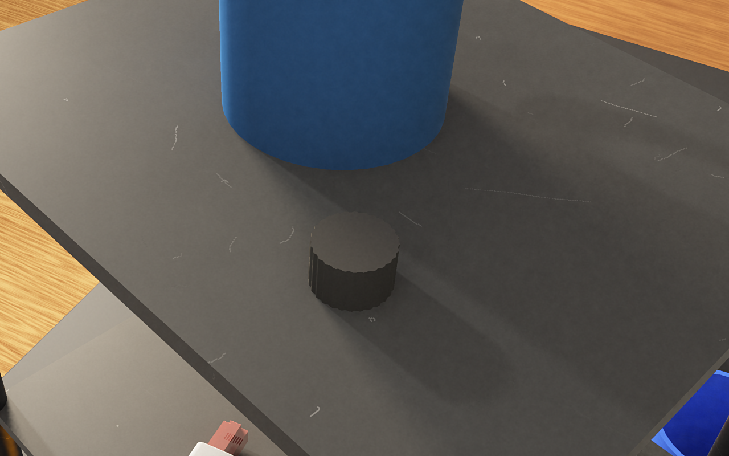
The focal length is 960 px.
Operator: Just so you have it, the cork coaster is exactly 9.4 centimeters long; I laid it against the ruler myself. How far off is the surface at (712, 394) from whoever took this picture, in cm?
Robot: 54.9 centimeters
